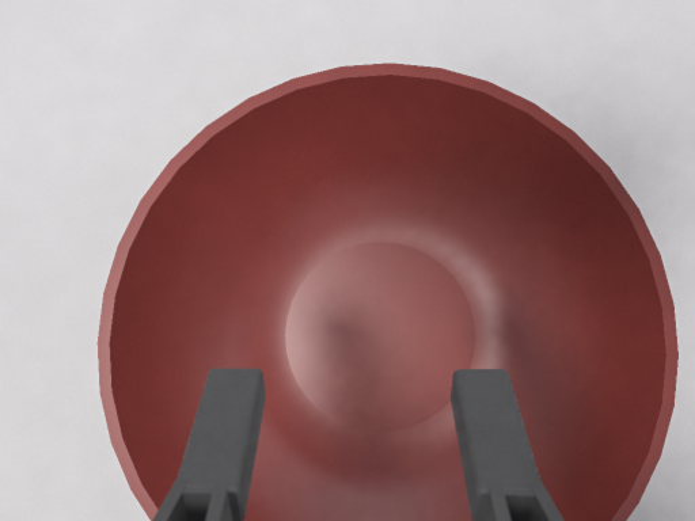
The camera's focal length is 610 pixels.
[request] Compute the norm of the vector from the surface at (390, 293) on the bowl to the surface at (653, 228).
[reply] Straight line: 8.5 cm.
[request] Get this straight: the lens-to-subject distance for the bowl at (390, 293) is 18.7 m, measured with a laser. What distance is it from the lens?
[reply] About 18.7 cm, going by the photo. Is 18.7 m a typo?
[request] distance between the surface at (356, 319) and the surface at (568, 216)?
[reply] Estimated: 6.8 cm.
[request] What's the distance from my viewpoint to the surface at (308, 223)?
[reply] 18.6 cm from the camera.
